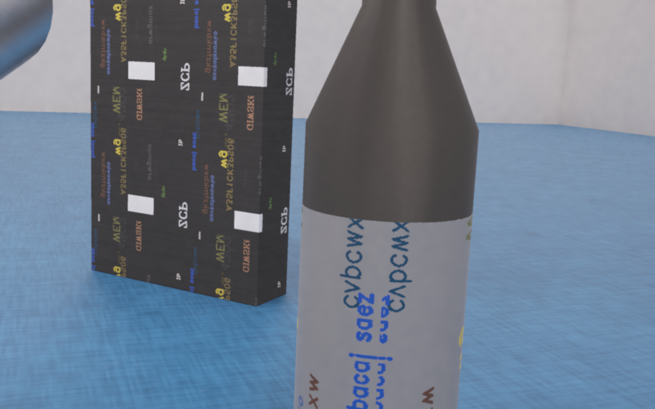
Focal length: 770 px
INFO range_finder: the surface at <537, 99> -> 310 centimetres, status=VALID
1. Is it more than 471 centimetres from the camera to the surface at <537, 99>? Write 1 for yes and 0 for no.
0
